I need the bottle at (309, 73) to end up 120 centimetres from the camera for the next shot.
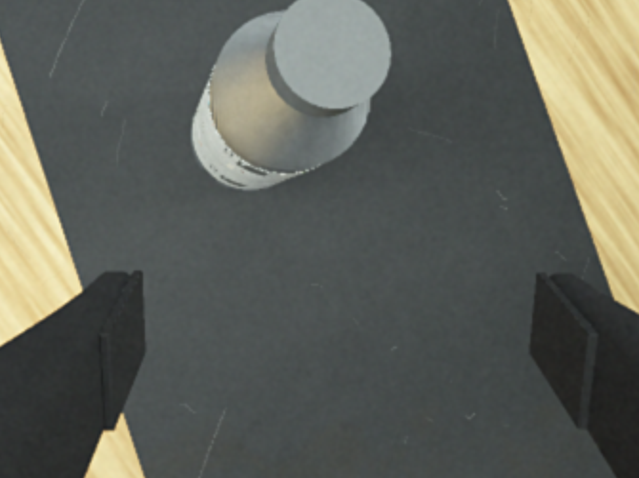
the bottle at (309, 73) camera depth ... 17 centimetres
